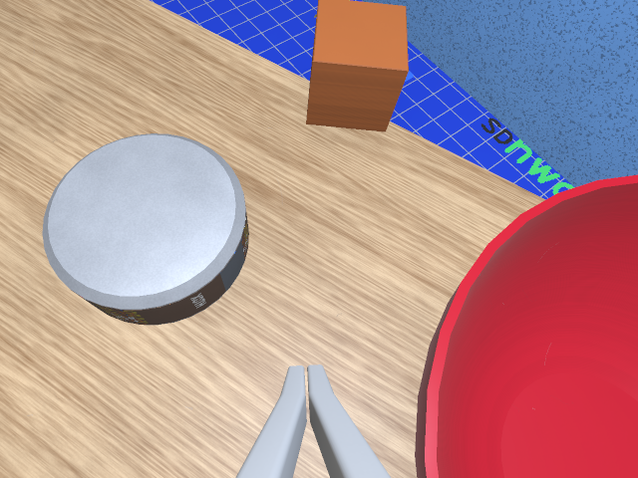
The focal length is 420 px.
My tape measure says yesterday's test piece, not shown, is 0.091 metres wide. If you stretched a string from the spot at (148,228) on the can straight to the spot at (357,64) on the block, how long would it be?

They're about 0.124 metres apart.

